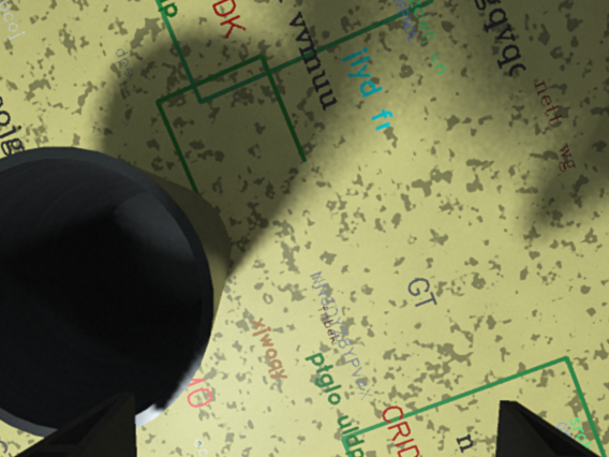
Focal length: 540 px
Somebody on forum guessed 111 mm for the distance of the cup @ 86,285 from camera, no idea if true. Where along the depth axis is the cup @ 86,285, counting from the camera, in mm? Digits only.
198
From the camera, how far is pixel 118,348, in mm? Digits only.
183
